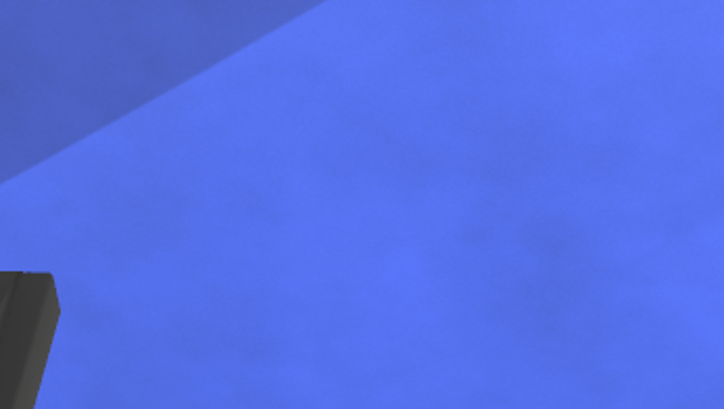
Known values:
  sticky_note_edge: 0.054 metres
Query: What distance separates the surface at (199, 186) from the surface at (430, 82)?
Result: 0.076 metres.
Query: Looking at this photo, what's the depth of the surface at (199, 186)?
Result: 0.401 metres.
